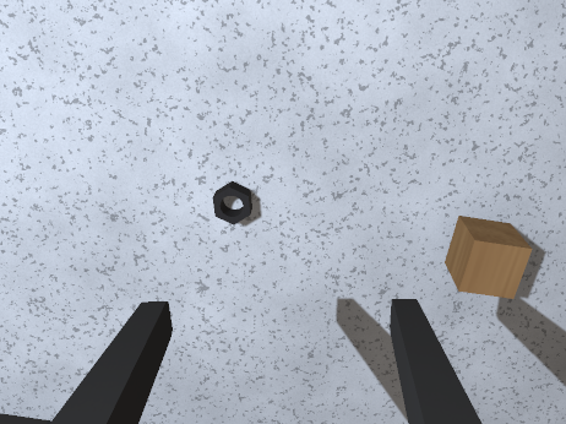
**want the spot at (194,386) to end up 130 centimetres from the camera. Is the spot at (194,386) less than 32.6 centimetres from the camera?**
Yes.

